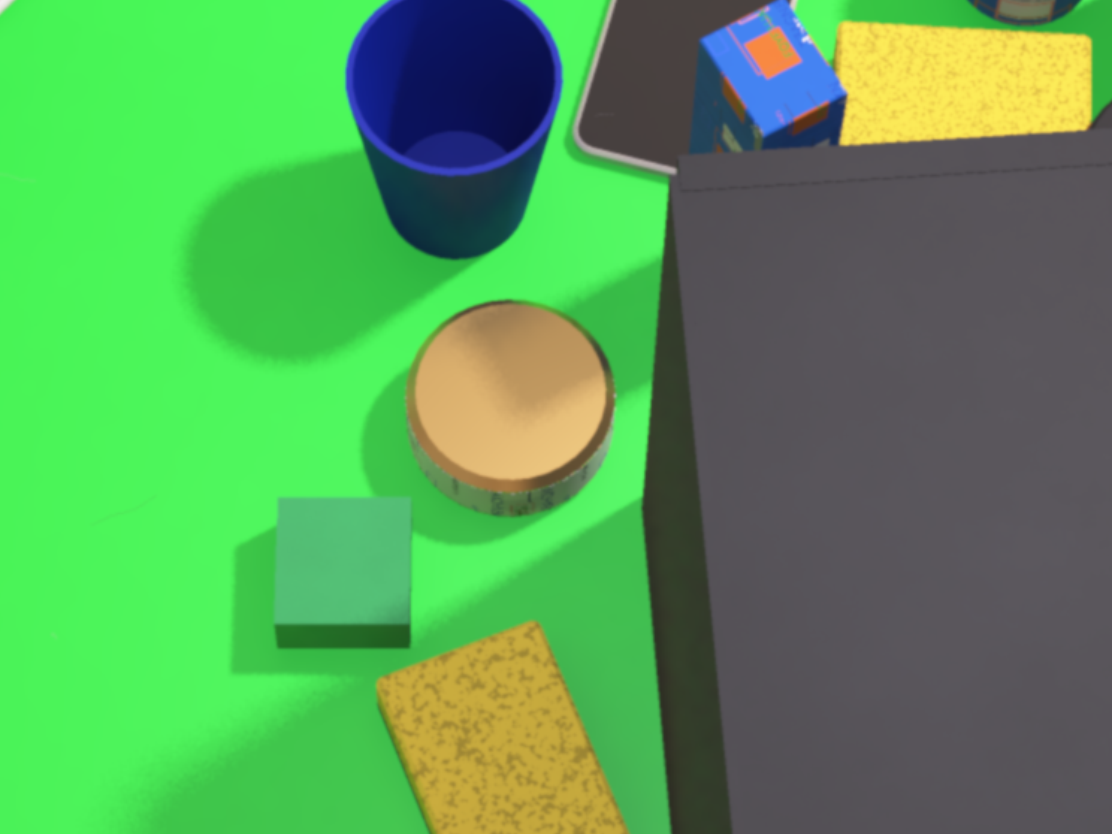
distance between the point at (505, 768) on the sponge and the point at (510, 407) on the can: 0.5 feet
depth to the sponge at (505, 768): 5.8 feet
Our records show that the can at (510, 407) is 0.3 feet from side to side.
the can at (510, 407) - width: 0.3 feet
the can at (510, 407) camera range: 6.5 feet
